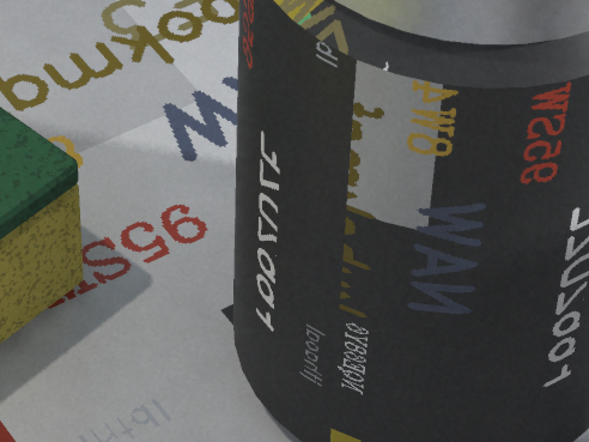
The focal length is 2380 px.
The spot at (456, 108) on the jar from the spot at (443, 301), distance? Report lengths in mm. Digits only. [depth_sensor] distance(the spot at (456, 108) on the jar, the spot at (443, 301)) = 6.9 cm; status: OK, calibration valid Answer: 69
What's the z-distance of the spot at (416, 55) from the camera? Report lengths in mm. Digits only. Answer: 555
